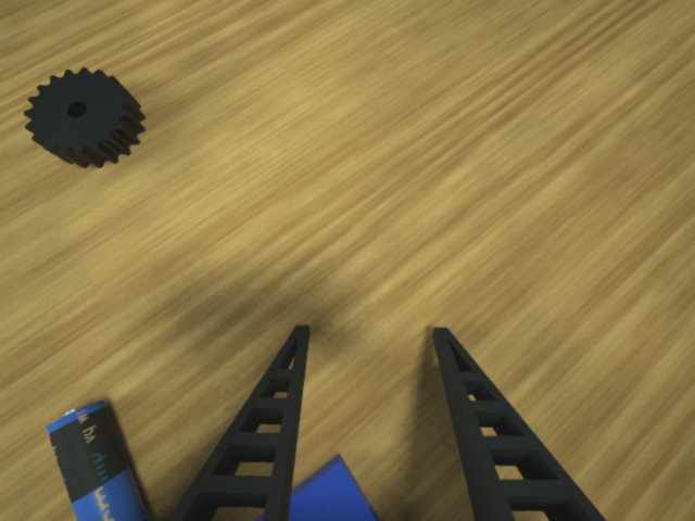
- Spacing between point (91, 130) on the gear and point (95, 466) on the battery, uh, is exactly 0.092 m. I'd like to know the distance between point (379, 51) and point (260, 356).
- It comes to 0.116 m.
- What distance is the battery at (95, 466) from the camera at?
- The camera is 0.067 m from the battery at (95, 466).
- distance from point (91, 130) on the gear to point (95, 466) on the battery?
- I get 0.092 m.
